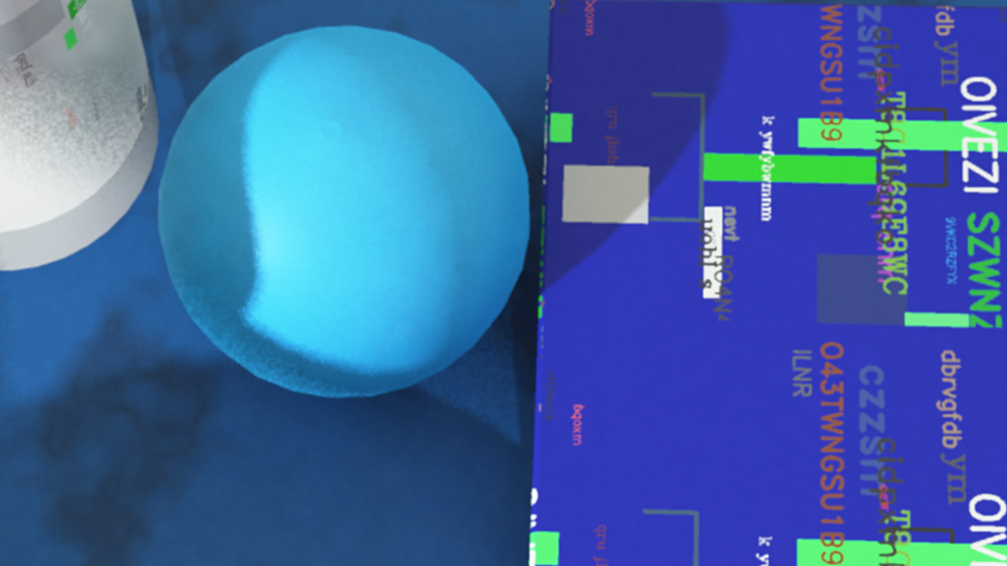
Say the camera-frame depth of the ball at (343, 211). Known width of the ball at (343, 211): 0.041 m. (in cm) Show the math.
Real size = 4.1 cm (your figure)
Opposite edges: (165, 256), (525, 166)
Size in the image = √((525 - 165)² + (256 - 166)²) = 371 px
Focal length ≈ 3640 px
Distance from the camera = focal length · real size / size in the image = 3640 · 4.1 / 371 = 40.2 cm
